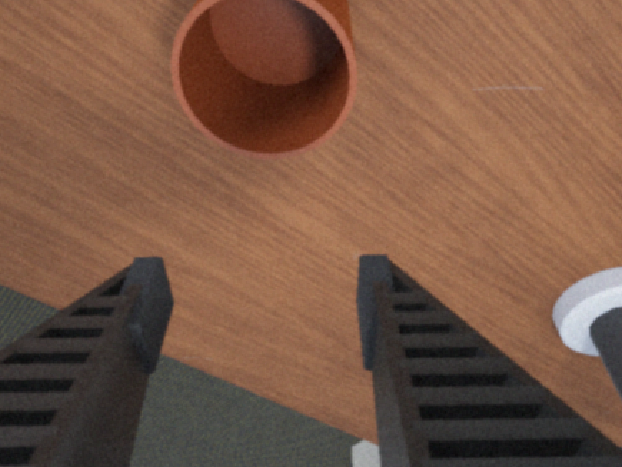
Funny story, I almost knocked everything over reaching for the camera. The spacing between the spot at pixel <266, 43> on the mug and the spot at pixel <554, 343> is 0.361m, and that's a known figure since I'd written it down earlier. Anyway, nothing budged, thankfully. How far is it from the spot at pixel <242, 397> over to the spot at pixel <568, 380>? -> 1.946m
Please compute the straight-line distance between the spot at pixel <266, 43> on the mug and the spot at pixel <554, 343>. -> 0.361m
